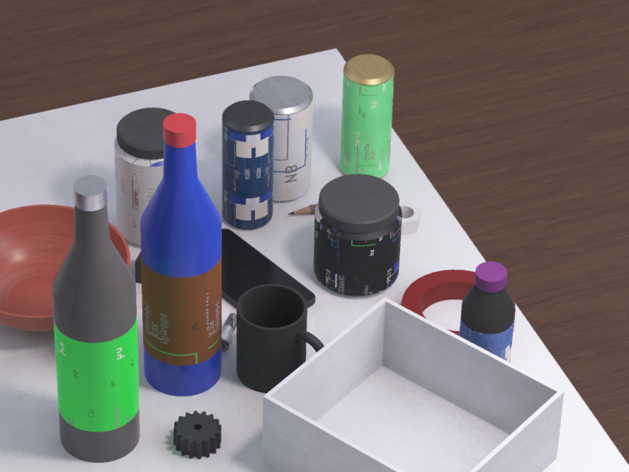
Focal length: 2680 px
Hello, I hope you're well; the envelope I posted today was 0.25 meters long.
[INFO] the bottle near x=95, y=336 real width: 0.07 meters
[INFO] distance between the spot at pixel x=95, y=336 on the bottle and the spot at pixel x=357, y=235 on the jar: 0.35 meters
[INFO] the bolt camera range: 2.64 meters
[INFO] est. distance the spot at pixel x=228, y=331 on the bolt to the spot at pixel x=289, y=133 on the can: 0.24 meters
